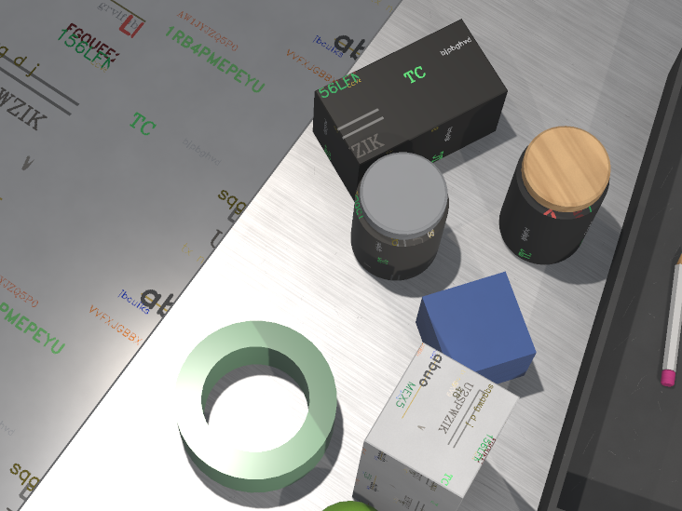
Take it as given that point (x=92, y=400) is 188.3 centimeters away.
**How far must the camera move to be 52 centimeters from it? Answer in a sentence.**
That would be 136.3 centimeters.

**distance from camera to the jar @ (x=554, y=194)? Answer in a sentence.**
The depth of the jar @ (x=554, y=194) is 114.7 centimeters.

